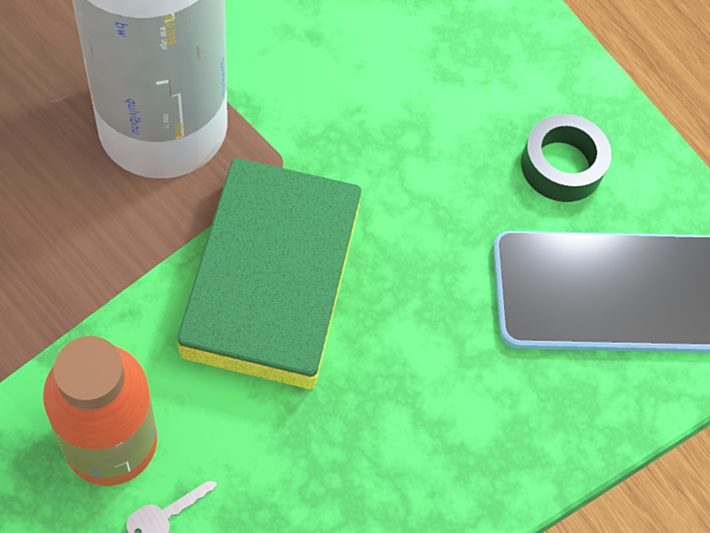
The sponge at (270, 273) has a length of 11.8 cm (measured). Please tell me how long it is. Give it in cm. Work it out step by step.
Actual size ≈ 11.8 cm, as given
There's nothing to calculate: the length is 11.8 cm.
